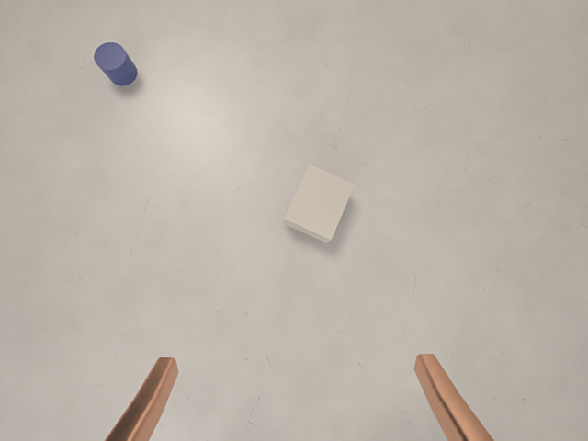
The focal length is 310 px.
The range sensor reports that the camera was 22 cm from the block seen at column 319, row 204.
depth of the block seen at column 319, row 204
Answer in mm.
220 millimeters
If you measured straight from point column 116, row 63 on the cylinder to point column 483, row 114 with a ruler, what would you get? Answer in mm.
297 millimeters
